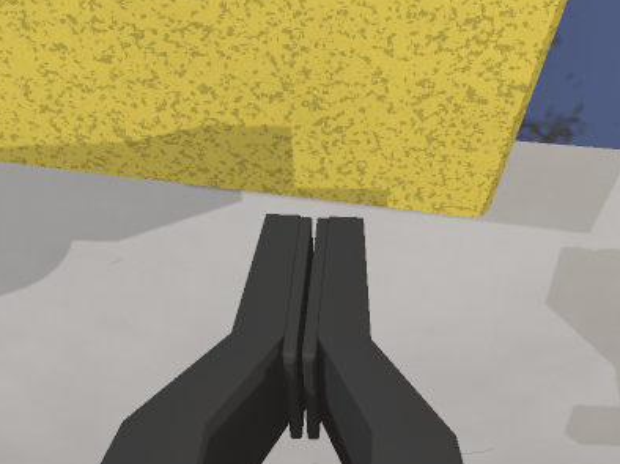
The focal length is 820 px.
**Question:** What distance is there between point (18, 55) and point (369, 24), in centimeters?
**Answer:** 6.1

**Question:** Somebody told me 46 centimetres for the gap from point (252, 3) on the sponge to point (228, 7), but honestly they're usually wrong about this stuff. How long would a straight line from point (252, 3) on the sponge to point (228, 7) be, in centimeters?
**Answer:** 0.4

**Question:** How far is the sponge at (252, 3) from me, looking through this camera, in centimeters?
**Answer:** 13.5

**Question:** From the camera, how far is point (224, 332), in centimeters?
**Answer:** 25.3

